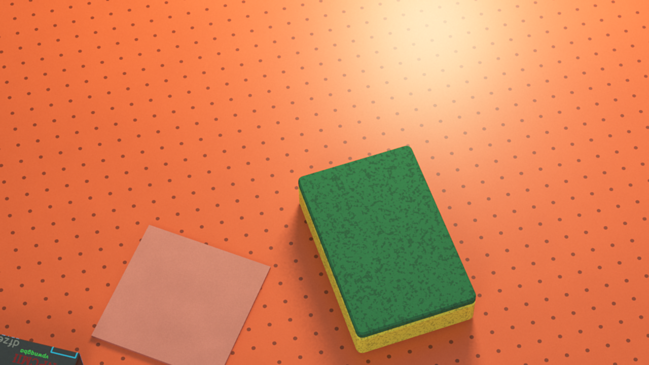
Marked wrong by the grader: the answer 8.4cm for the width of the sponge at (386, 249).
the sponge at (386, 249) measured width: 7.4cm
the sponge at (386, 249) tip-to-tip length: 11.3cm
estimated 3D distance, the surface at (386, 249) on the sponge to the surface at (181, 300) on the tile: 12.3cm
